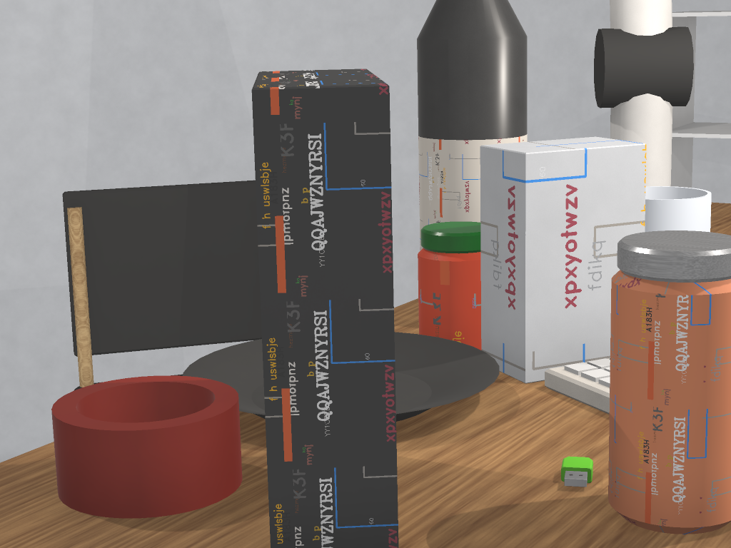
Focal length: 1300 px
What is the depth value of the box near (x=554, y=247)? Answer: 89.2 cm.
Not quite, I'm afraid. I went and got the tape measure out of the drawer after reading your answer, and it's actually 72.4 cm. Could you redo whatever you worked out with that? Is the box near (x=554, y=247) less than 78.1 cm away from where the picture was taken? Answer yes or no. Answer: Yes.
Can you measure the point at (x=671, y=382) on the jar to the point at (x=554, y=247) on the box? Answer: 22.7 cm.
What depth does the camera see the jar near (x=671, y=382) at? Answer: 50.5 cm.
